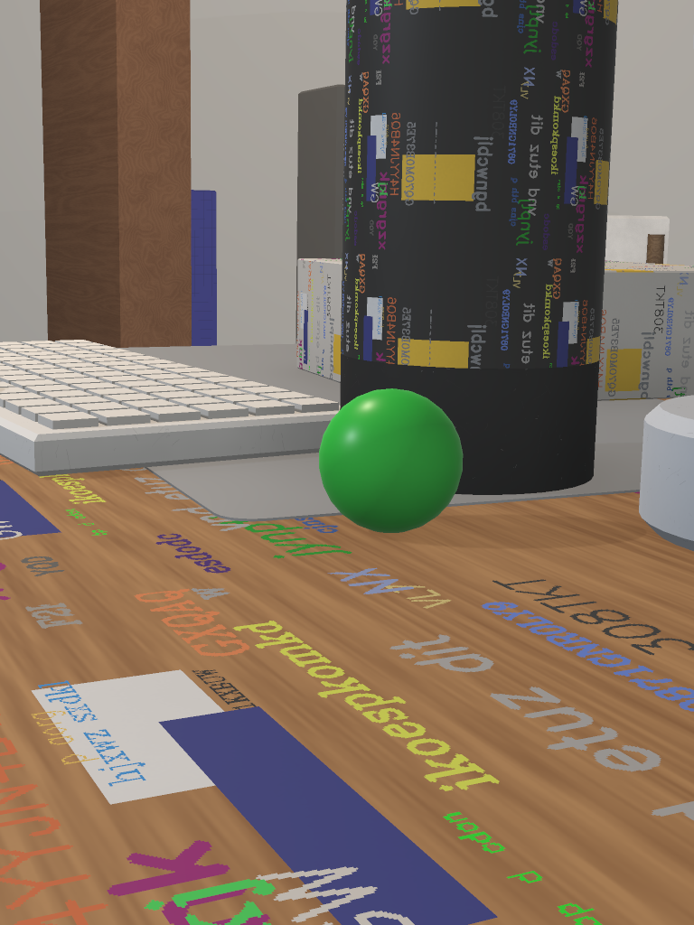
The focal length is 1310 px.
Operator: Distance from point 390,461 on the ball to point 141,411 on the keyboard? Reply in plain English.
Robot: Roughly 0.148 m.
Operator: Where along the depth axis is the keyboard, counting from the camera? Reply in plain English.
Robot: It's about 0.463 m away.
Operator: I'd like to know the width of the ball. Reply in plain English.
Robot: Something like 0.039 m.
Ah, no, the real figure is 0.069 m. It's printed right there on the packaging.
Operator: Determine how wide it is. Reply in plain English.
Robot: It's 0.069 m, as stated.
